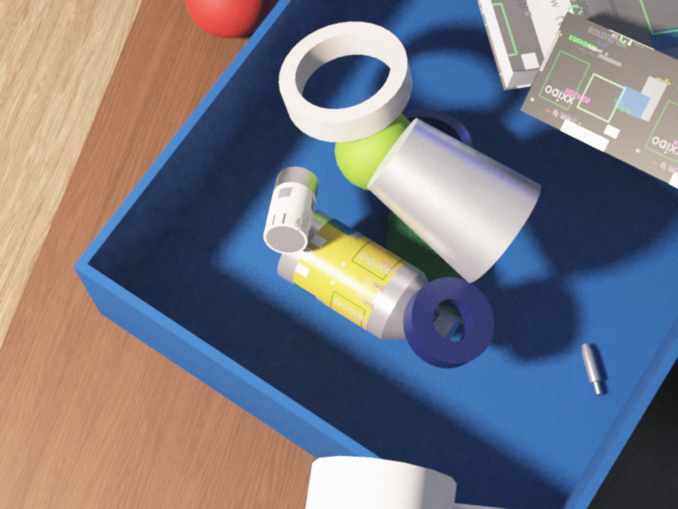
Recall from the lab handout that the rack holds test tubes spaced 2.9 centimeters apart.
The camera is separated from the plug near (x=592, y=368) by 104.5 centimeters.
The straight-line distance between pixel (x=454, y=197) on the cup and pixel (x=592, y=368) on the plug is 20.9 centimeters.
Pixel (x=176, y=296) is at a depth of 107.2 centimeters.
